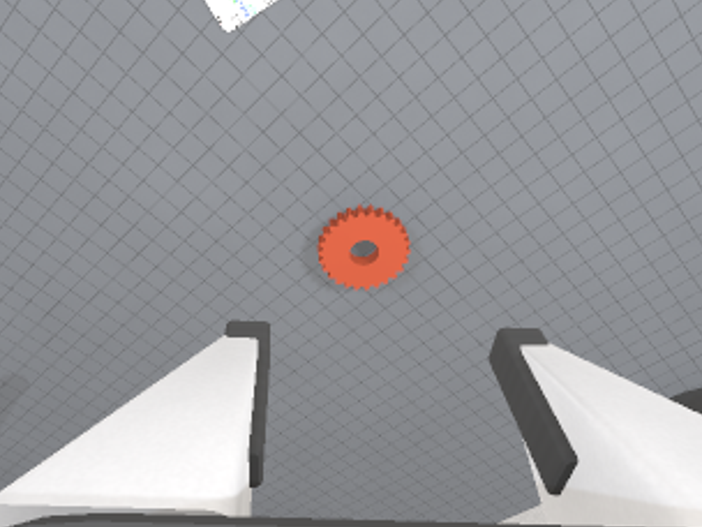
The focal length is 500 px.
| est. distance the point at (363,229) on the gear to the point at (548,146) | 8.7 cm |
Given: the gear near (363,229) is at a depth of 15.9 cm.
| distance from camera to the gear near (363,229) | 15.9 cm |
